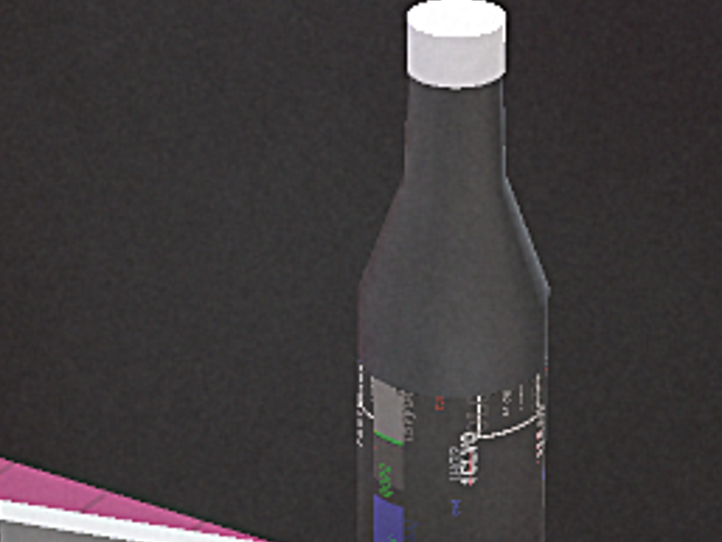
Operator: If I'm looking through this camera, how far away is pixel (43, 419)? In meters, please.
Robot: 1.93
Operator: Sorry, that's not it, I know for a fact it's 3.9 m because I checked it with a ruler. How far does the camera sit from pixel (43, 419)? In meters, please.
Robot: 3.9
